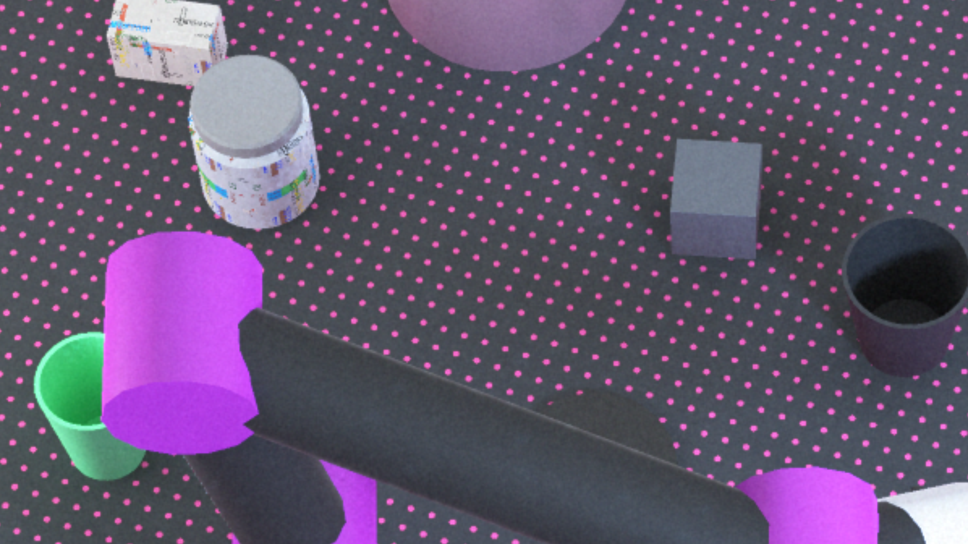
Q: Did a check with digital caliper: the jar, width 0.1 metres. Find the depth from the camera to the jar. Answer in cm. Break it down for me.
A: Actual span = 10.0 cm (as stated)
Edges: (196, 153), (310, 129)
Span in pixels = sqrt((310 - 196)^2 + (153 - 129)^2) = 116 px
Focal length ≈ 4460 px
Depth = focal length * actual span / span in pixels = 4460 * 10.0 / 116 = 384.5 cm
